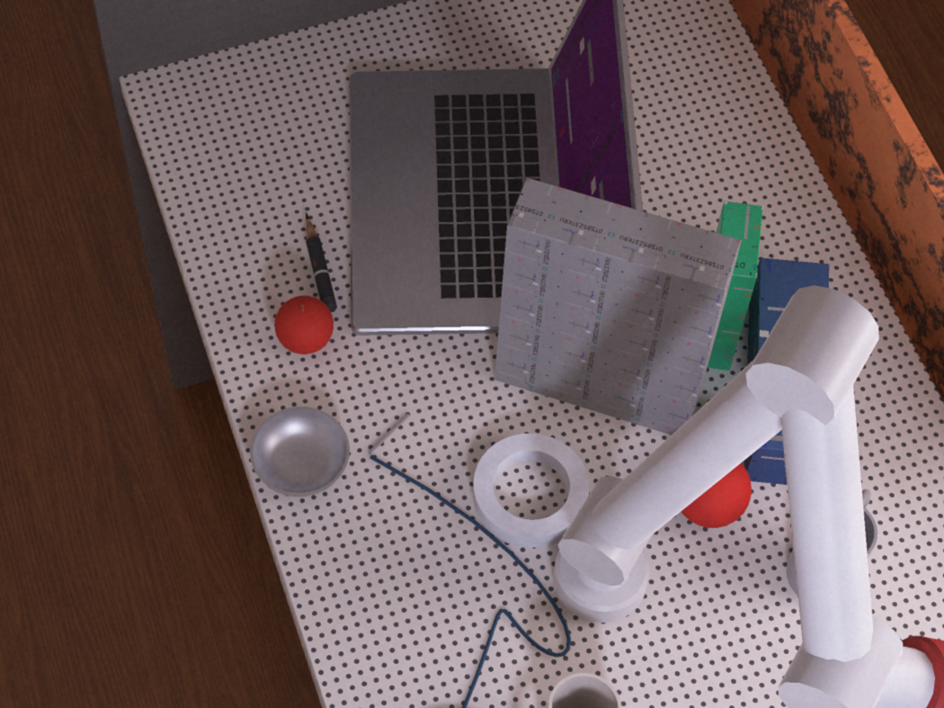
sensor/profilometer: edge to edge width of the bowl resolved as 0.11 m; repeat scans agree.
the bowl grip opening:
0.11 m
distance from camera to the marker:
2.33 m
